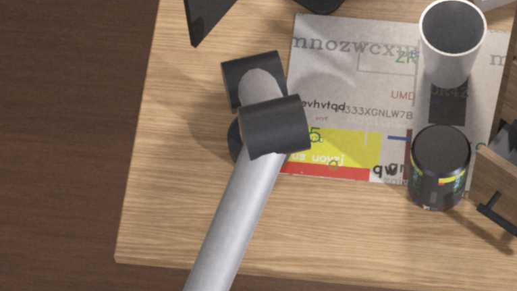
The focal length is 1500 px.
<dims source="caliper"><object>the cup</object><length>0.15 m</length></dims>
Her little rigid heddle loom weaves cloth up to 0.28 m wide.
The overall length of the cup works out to 0.15 m.
